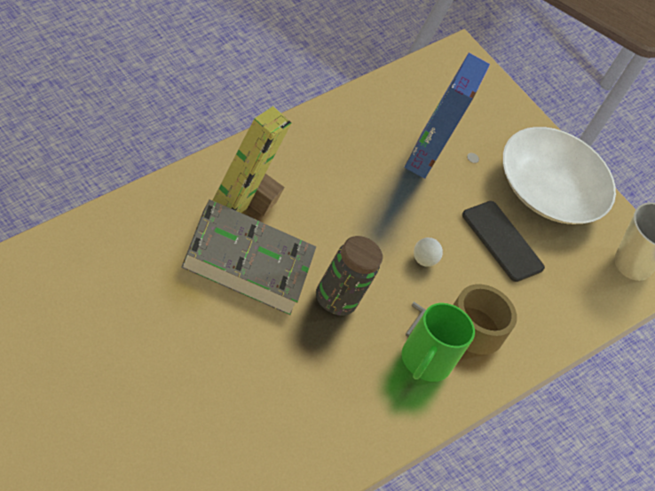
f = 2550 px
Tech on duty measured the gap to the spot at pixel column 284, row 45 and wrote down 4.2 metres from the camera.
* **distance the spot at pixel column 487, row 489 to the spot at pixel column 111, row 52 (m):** 0.93
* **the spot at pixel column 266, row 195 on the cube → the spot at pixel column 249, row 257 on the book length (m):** 0.1
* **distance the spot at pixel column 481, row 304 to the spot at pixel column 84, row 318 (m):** 0.5
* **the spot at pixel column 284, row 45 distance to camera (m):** 4.2
